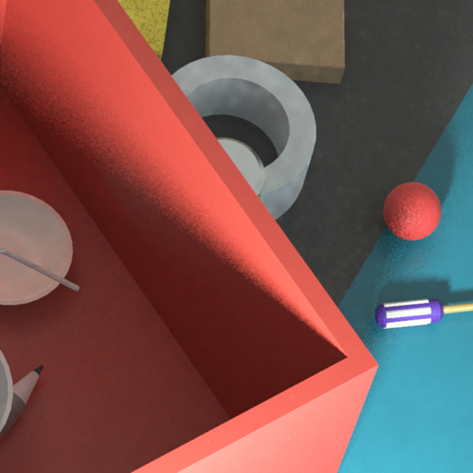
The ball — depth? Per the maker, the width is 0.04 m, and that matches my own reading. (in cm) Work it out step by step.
Physical span = 4.0 cm (given)
Opposite edges: (392, 191), (432, 231)
Span in pixels = √((432 - 392)² + (231 - 191)²) = 57 px
Focal length ≈ 3150 px
Distance from the camera = focal length · physical span / span in pixels = 3150 · 4.0 / 57 = 221.1 cm
